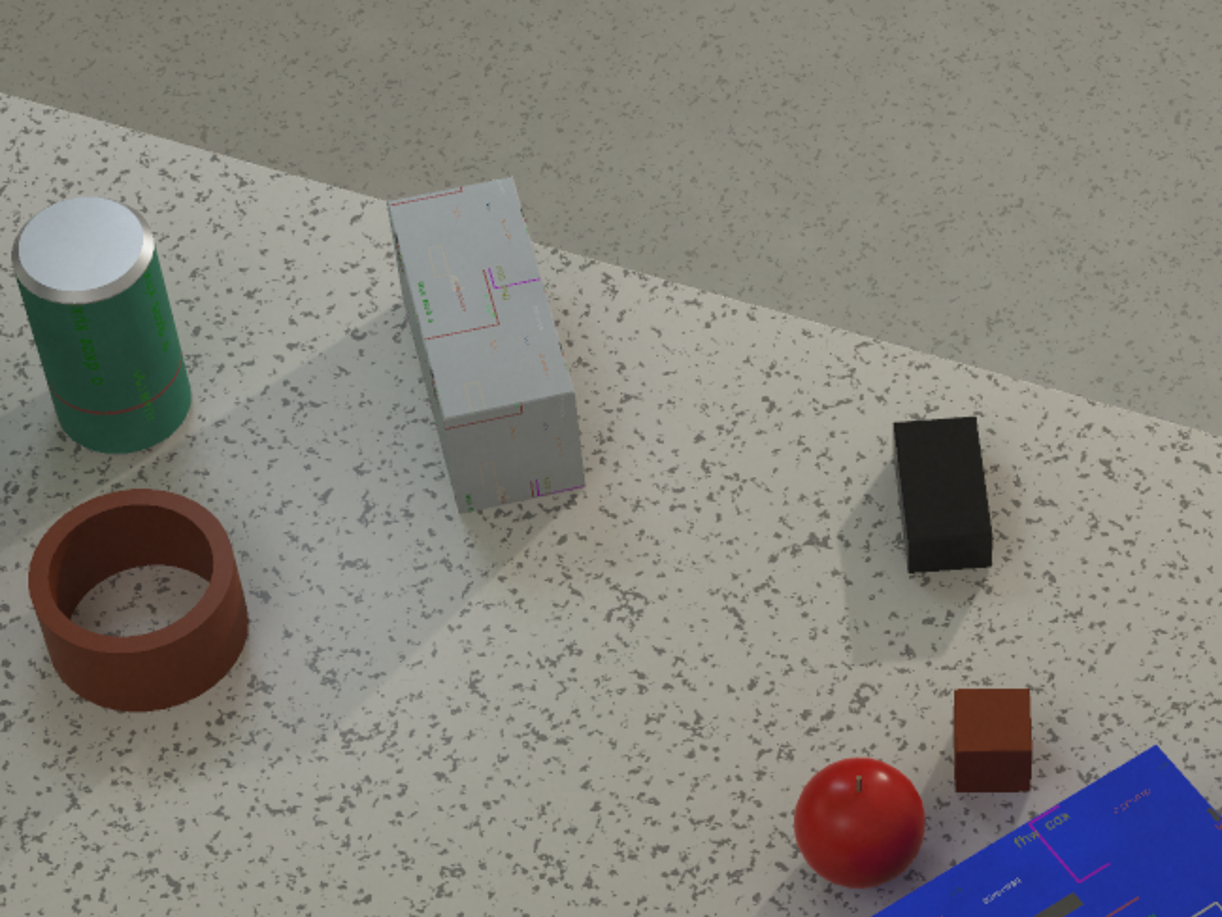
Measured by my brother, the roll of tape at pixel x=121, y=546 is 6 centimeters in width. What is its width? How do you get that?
Physical size ≈ 6.0 cm, as given
So the width is 6.0 cm.
